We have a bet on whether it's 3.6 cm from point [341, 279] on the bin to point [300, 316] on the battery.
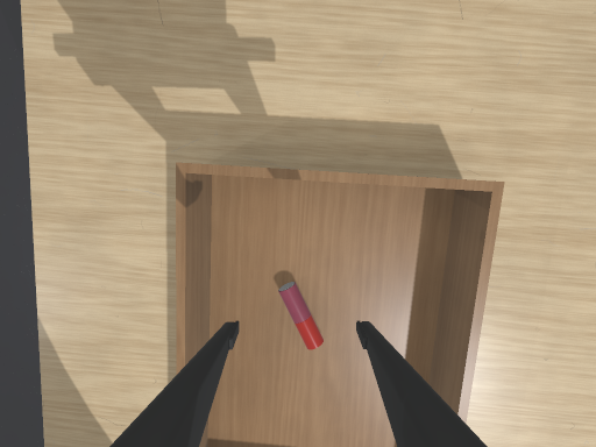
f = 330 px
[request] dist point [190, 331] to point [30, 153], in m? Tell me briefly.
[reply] roughly 0.182 m
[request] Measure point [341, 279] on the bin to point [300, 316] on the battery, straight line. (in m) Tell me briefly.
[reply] Approximately 0.04 m.
